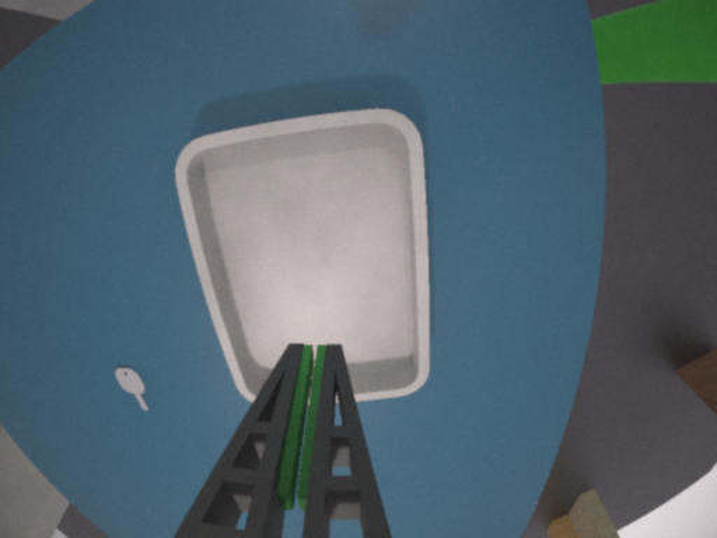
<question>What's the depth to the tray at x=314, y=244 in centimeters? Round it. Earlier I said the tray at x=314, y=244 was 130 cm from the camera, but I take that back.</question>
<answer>19 cm</answer>
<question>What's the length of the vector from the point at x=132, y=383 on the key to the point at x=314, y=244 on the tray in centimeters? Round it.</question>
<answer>19 cm</answer>
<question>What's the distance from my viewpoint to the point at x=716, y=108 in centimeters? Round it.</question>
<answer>86 cm</answer>
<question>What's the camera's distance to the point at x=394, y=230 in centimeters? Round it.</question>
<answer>18 cm</answer>
